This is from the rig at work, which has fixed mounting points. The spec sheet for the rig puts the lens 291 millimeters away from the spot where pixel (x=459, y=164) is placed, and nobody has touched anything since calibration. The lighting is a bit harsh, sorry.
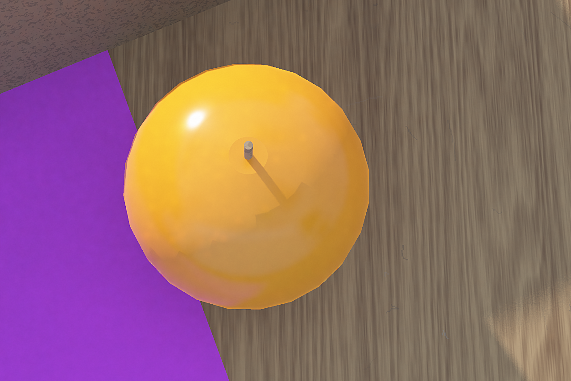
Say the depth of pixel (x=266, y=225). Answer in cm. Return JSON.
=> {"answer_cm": 22.8}
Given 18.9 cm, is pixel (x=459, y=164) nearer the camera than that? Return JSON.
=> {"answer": false}
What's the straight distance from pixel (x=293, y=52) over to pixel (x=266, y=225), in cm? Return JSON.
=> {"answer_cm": 8.5}
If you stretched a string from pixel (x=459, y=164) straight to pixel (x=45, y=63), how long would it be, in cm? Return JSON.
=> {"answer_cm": 12.2}
